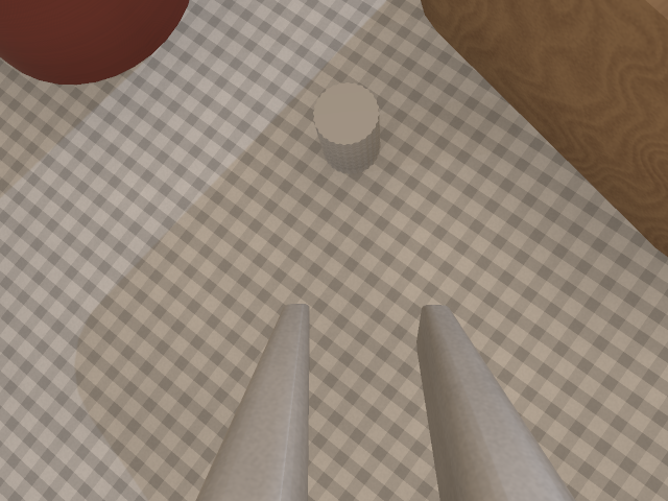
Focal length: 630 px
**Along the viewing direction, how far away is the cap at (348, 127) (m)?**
0.184 m

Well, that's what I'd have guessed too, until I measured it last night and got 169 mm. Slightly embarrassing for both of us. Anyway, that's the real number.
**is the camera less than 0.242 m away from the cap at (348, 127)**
Yes

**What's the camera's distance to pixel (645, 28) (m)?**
0.124 m

